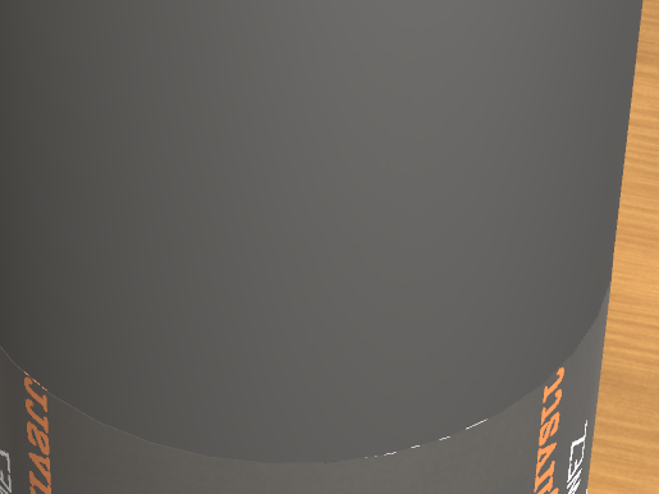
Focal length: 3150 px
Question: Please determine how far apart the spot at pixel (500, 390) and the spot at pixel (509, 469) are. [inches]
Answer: About 0.6 in.

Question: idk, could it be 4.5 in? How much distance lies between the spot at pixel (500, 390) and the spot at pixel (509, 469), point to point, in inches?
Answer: About 0.6 in.

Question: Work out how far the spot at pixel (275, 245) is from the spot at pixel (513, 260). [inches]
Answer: About 1.3 in.

